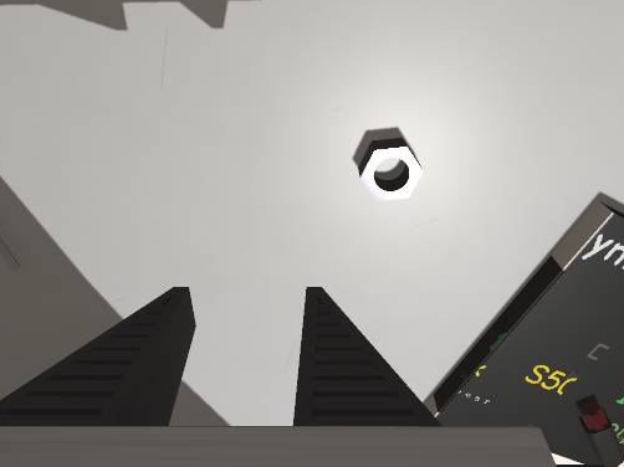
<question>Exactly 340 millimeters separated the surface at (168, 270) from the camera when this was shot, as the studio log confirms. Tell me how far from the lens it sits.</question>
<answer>340 millimeters</answer>
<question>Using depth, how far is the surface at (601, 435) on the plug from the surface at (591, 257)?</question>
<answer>155 millimeters</answer>
